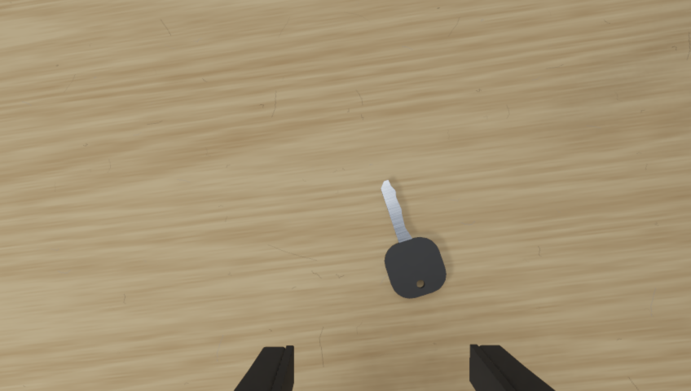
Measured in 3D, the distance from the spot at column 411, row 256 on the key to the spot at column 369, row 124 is 0.071m.
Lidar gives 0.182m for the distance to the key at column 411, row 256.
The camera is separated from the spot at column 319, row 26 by 0.199m.
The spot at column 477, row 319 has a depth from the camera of 0.181m.
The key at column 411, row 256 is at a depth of 0.182m.
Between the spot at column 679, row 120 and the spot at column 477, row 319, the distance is 0.141m.
